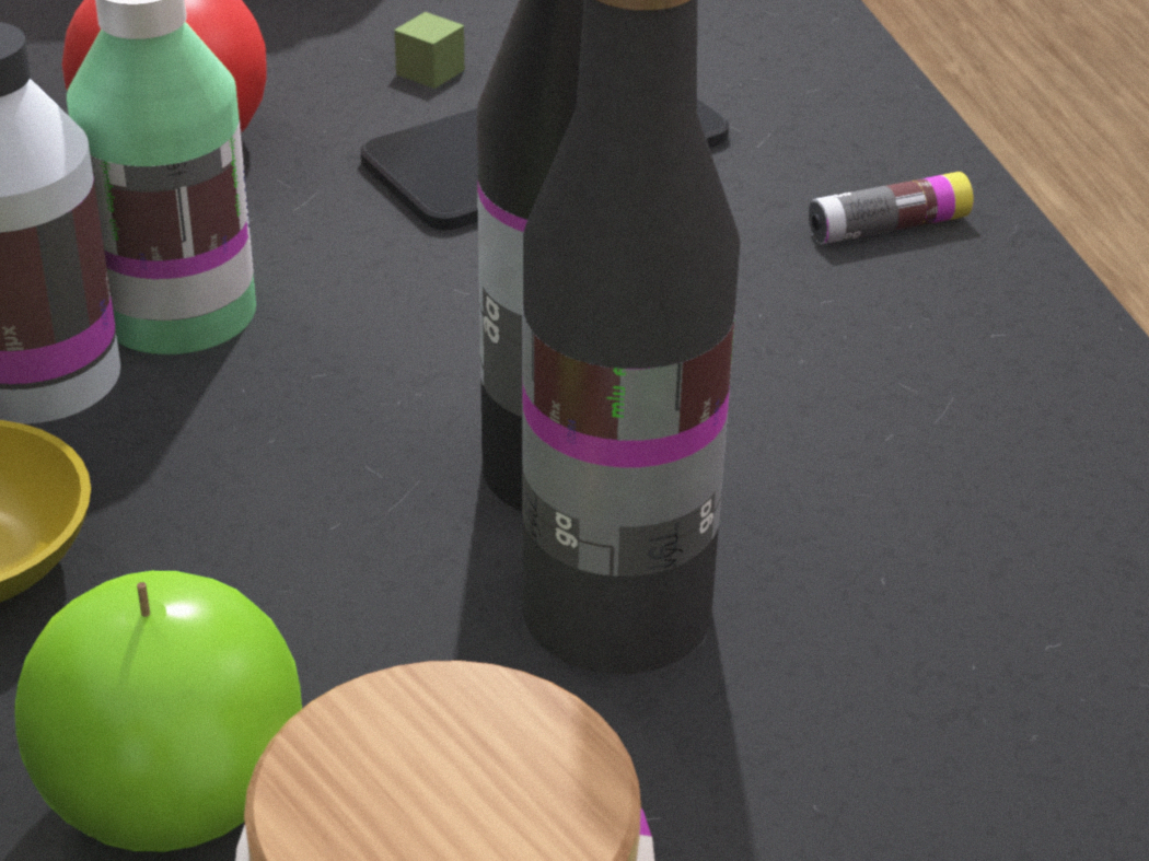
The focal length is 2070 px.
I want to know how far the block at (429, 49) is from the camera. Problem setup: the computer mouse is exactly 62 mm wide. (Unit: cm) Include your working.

Real size ≈ 3.0 cm
Endpoints: (395, 51), (462, 48)
Size in the image = sqrt((462 - 395)^2 + (51 - 48)^2) = 67 px
Distance from the camera = focal length * real size / size in the image = 2070 * 3.0 / 67 = 92.7 cm
